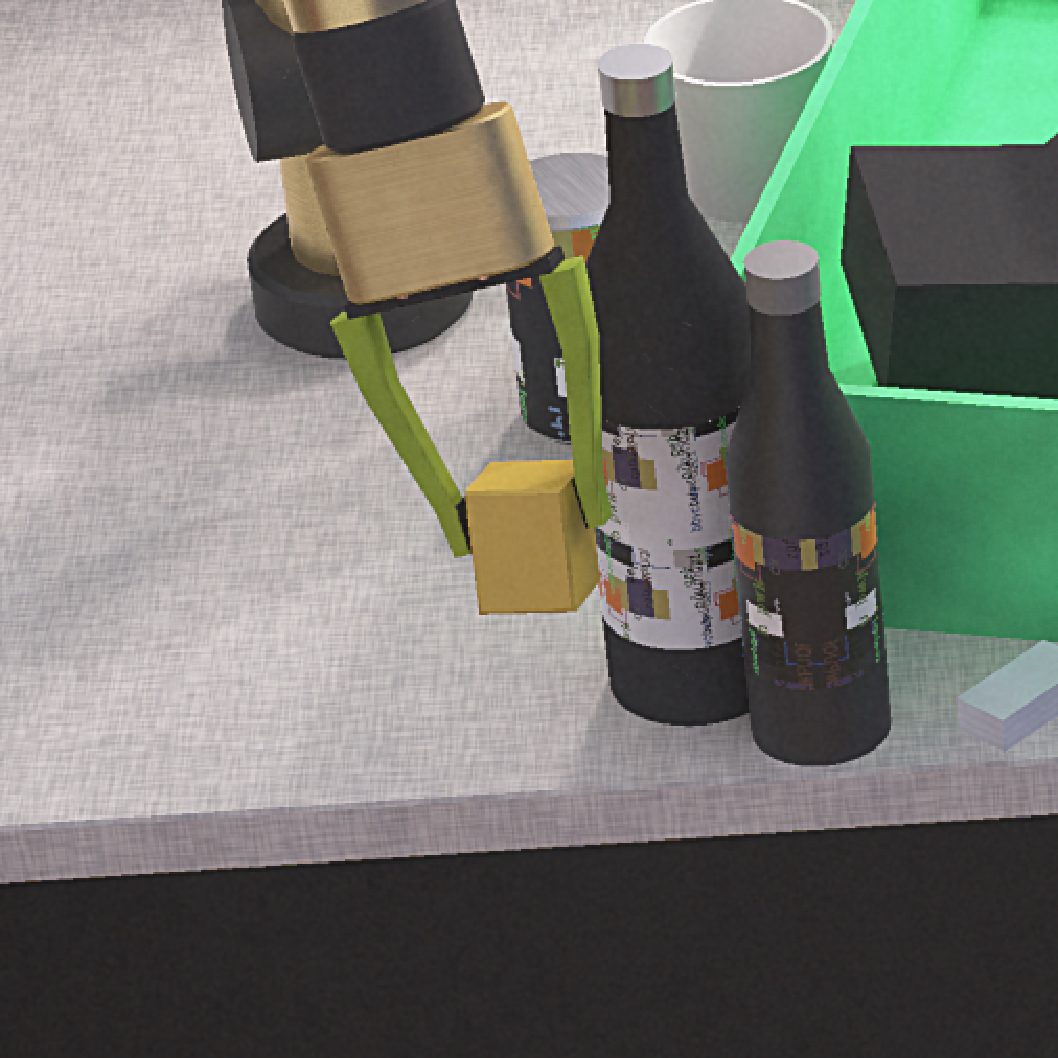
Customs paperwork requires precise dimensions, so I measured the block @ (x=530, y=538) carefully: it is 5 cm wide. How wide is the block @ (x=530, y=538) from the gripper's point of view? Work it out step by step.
Real span ~ 5.0 cm (as stated)
There's nothing to calculate: the width is 5.0 cm.
